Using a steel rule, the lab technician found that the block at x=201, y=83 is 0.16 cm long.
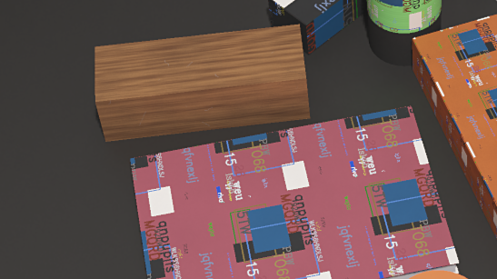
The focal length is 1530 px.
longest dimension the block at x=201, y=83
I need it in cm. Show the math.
0.16 cm can't be right, so I'll go by the picture.
Depth ≈ 117.8 cm
Edge pixels: (95, 94), (305, 71)
Size in the image = sqrt((305 - 95)^2 + (94 - 71)^2) = 211 px
Physical size = depth * size in the image / focal length = 117.8 * 211 / 1530 = 16.2 cm
